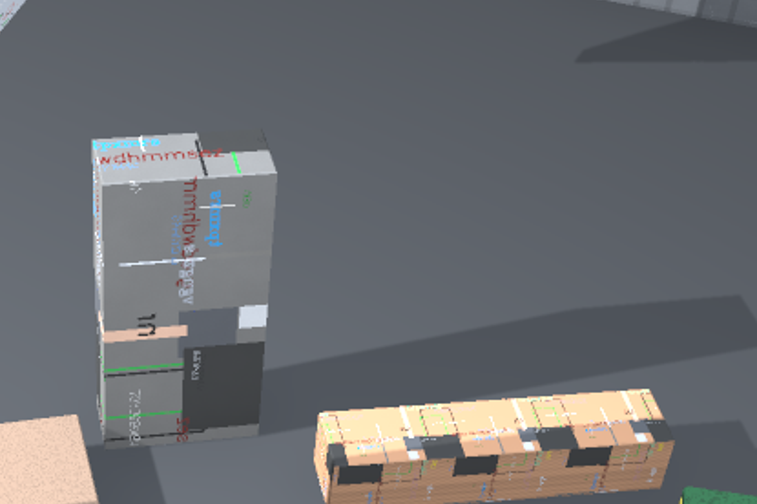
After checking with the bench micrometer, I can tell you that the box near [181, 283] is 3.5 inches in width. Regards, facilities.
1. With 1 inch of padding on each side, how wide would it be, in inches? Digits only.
5.5
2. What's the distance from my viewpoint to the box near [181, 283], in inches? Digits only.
33.2
